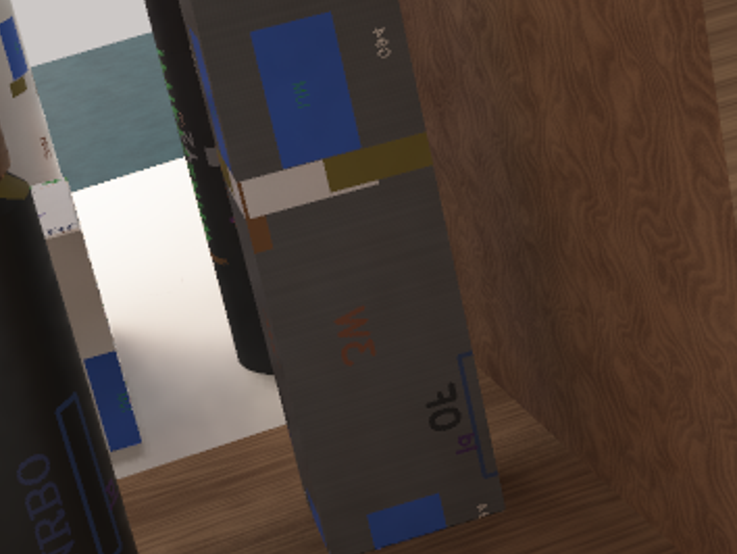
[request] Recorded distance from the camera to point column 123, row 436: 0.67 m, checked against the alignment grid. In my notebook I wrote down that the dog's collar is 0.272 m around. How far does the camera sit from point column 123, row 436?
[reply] 0.67 m.
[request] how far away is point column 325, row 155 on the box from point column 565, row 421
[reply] 0.131 m.
